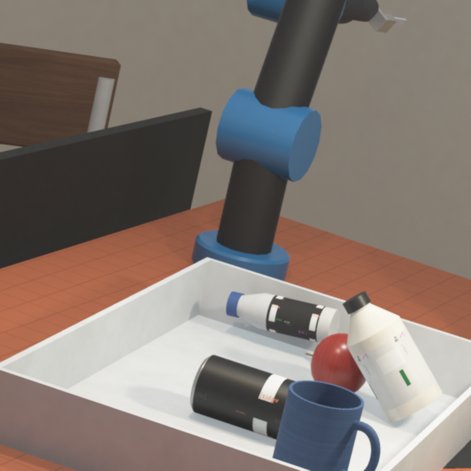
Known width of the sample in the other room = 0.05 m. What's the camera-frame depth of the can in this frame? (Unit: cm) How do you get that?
Actual size: about 6.5 cm
Edge pixels: (230, 424), (249, 366)
Size in pixels = sqrt((249 - 230)^2 + (424 - 366)^2) = 61 px
Focal length: about 2350 px
Distance = focal length * actual size / size in pixels = 2350 * 6.5 / 61 = 250.4 cm
